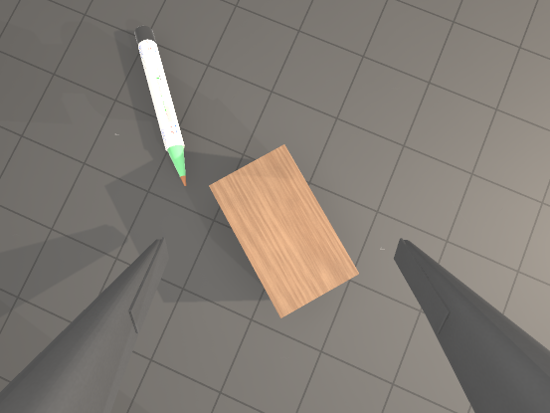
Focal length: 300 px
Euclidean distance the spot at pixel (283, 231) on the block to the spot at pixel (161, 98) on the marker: 14.3cm
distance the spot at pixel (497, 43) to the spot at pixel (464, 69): 3.6cm
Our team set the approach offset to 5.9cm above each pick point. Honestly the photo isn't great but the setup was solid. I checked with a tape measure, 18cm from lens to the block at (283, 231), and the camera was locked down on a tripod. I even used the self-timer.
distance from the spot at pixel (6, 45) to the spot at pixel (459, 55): 37.3cm
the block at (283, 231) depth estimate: 18cm
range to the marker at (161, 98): 22.1cm
